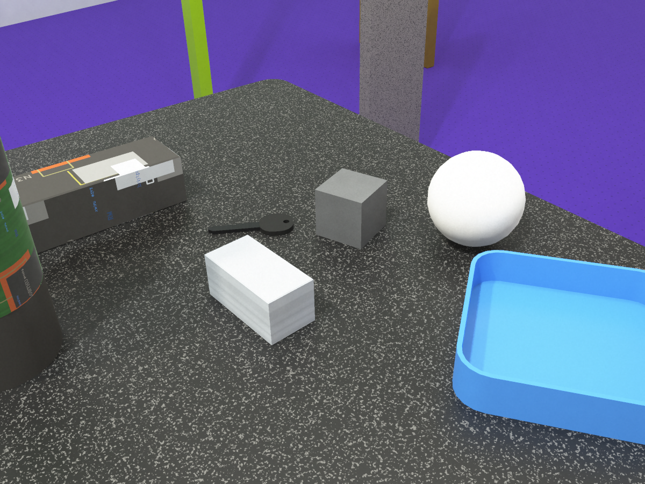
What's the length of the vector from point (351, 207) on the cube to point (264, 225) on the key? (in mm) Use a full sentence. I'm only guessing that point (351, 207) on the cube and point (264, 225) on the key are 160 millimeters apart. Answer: Measured point to point, point (351, 207) on the cube and point (264, 225) on the key are 62 millimeters apart.
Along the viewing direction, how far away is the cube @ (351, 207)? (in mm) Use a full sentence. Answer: Seen from the camera, the cube @ (351, 207) lies at a depth of 388 millimeters.
